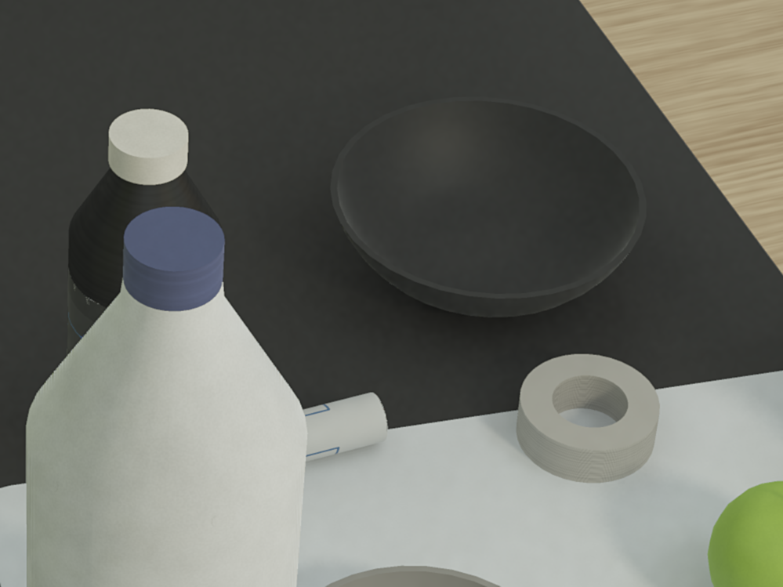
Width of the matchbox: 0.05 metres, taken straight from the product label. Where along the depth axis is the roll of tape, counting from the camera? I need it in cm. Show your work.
Physical size ~ 5.8 cm
Edge pixels: (518, 409), (656, 427)
Size in pixels = sqrt((656 - 518)**2 + (427 - 409)**2) = 139 px
Focal length ~ 3360 px
Distance from the camera = focal length * physical size / size in pixels = 3360 * 5.8 / 139 = 140.2 cm
